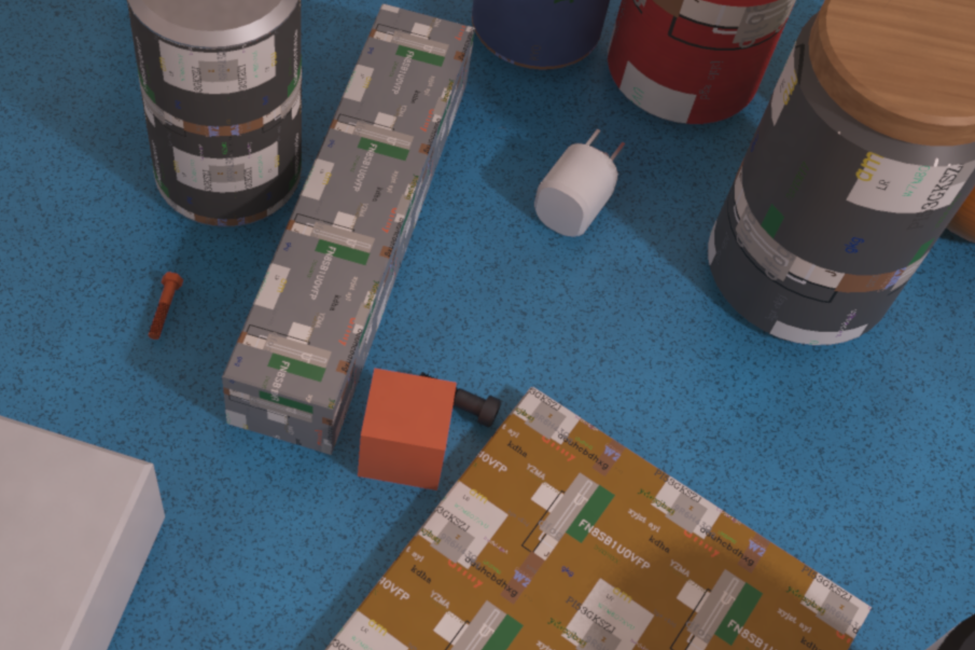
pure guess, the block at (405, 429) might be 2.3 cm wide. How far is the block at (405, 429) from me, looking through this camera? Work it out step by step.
Real size: about 3.2 cm
Edge pixels: (363, 421), (446, 436)
Size in pixels = sqrt((446 - 363)^2 + (436 - 421)^2) = 84 px
Focal length: about 1340 px
Distance = focal length * real size / size in pixels = 1340 * 3.2 / 84 = 51.0 cm
